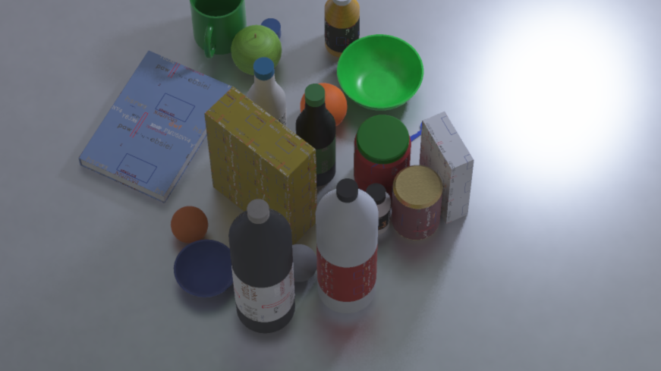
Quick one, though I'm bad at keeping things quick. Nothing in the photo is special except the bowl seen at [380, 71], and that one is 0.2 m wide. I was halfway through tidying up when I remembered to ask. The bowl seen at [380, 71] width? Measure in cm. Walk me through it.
Physical span ≈ 20.0 cm (from the question)
Answer: 20.0 cm
